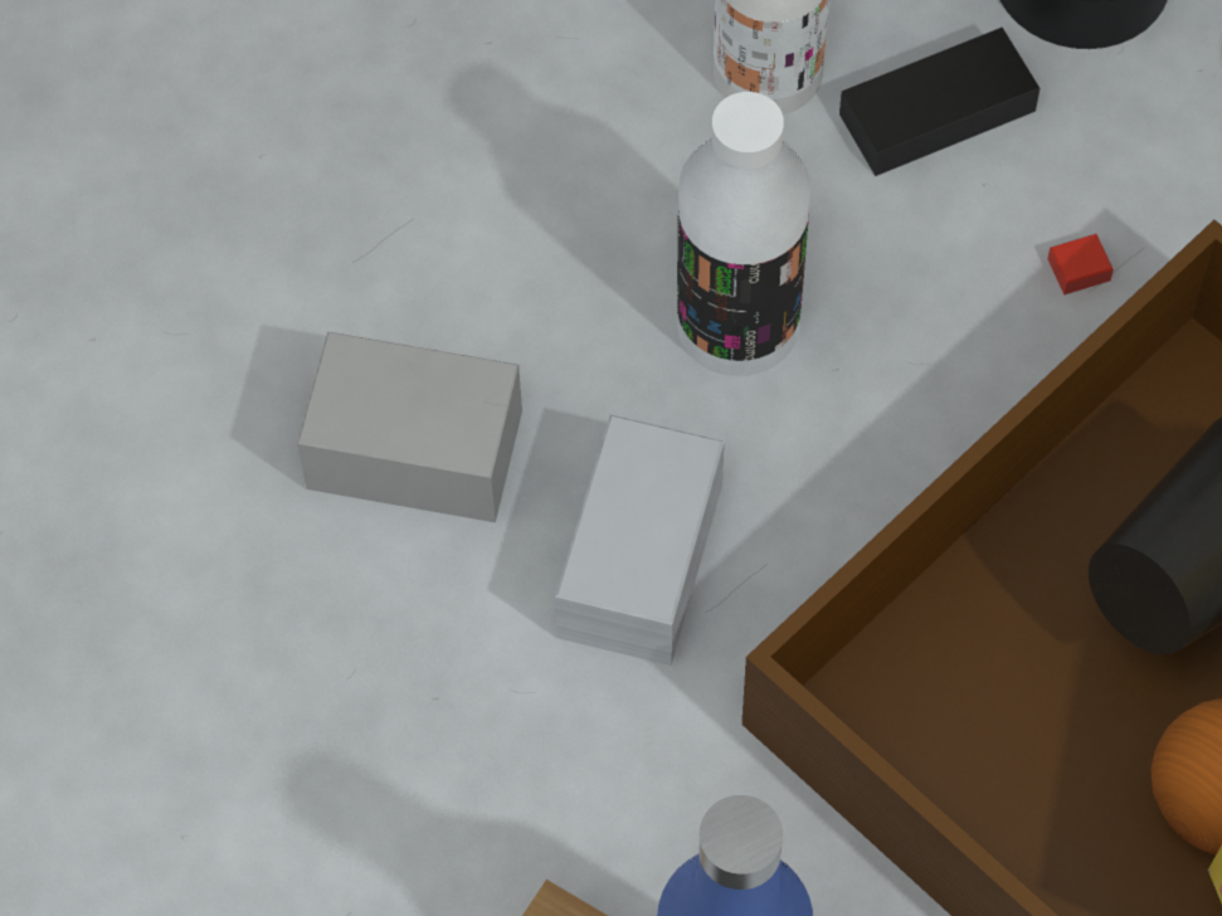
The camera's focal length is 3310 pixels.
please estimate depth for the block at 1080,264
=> 1.54 m.
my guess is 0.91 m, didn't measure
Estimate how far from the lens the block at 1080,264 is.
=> 1.54 m.
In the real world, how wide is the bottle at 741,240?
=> 0.06 m.
